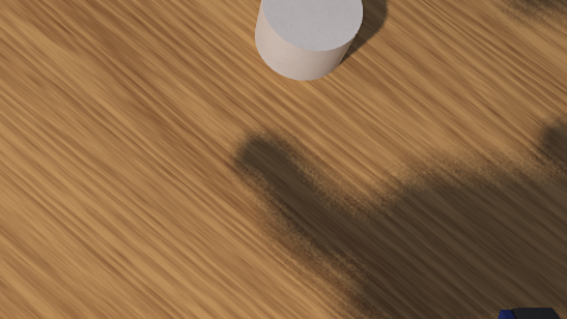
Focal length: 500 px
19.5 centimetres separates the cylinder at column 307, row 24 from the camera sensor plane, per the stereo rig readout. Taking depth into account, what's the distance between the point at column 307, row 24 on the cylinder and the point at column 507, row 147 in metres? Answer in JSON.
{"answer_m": 0.105}
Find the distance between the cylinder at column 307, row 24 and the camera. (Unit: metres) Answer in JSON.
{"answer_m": 0.195}
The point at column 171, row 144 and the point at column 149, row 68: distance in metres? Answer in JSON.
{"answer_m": 0.034}
